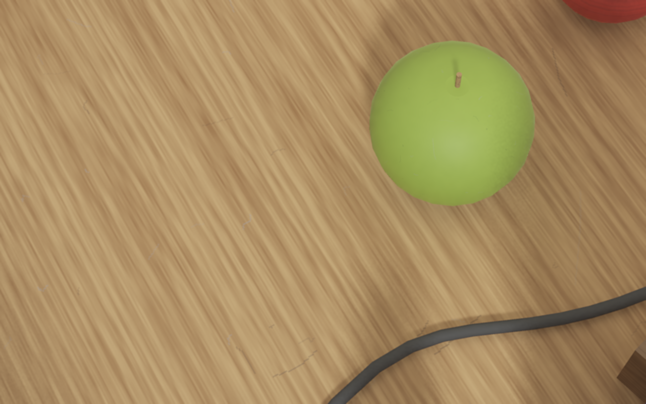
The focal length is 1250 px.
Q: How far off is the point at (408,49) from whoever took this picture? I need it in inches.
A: 26.3 inches
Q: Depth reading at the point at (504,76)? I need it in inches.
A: 23 inches
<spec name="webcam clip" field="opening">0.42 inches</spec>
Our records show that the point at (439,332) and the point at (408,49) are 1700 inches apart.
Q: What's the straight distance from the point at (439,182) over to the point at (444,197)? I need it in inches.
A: 0.5 inches
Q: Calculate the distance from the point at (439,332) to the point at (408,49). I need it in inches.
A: Roughly 6.4 inches. The 1700 inches figure must have the wrong number or unit.
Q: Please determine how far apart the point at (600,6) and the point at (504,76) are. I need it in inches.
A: 3.5 inches
